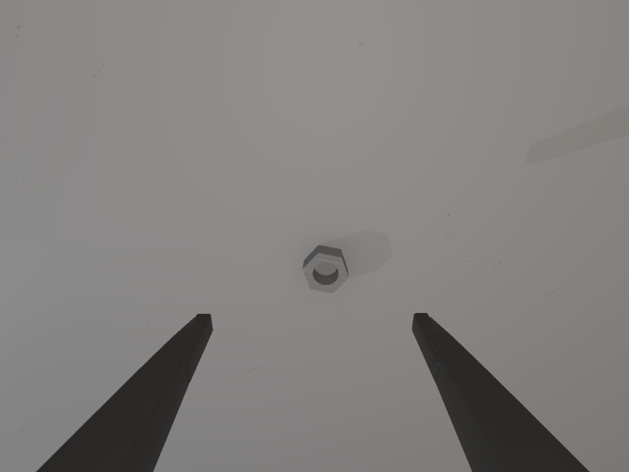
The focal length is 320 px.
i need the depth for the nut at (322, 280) 8.3 inches
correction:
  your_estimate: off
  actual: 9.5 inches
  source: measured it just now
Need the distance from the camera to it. 9.5 inches
